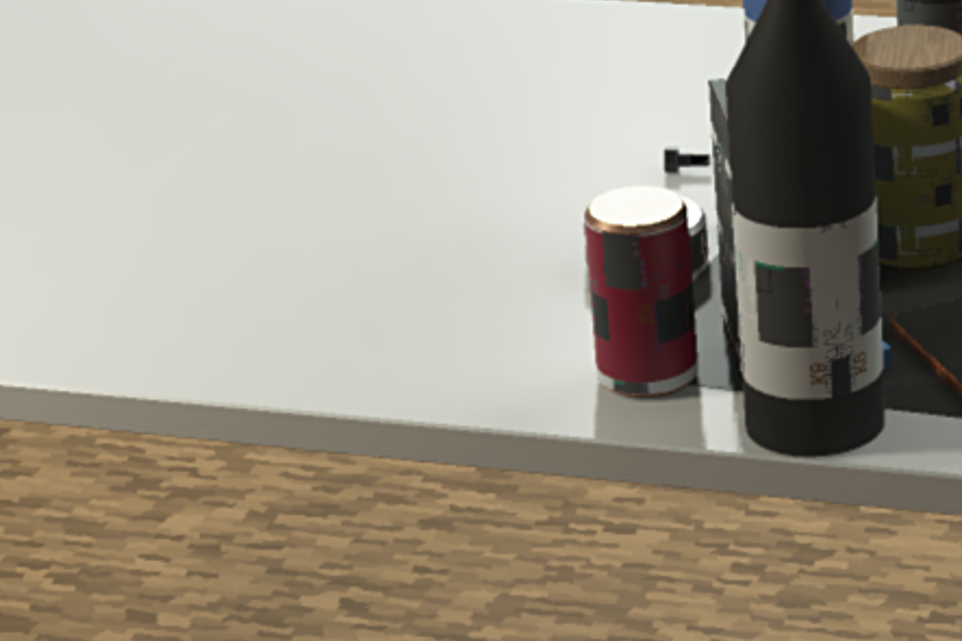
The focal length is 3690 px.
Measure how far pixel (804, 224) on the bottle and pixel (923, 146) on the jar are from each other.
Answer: Estimated: 0.27 metres.
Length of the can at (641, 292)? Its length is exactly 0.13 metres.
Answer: The stated value is 0.13 metres.
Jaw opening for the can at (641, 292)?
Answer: 0.06 metres
